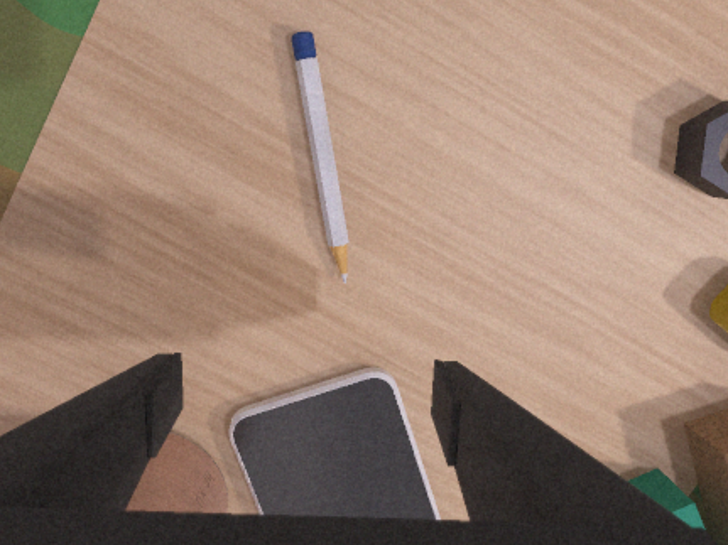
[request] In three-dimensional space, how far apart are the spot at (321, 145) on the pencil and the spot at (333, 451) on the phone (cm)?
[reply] 12.5
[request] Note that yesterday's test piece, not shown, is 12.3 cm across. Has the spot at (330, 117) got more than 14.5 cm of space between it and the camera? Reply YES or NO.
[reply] YES
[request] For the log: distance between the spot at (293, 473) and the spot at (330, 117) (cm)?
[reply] 14.7
